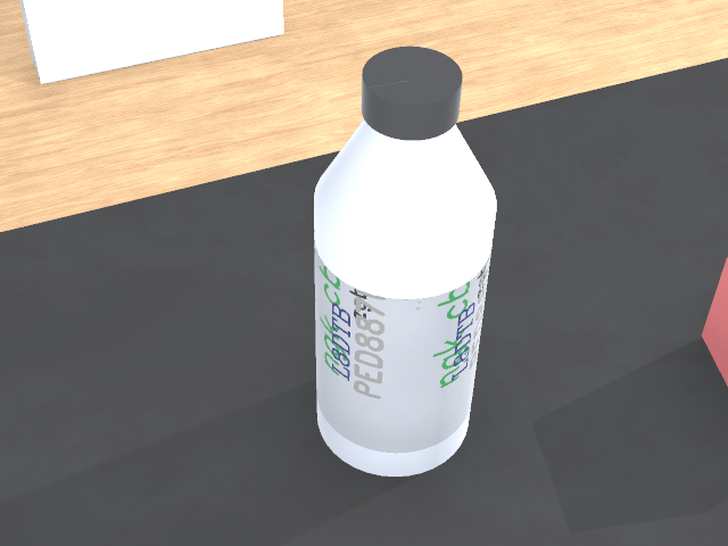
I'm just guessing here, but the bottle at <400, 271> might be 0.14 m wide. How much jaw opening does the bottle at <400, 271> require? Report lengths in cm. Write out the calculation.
Distance ≈ 38.9 cm
Opposite edges: (314, 261), (489, 261)
Span in the image = 489 - 314 = 175 px
Focal length ≈ 1180 px
True span = distance * span in the image / focal length = 38.9 * 175 / 1180 = 5.8 cm
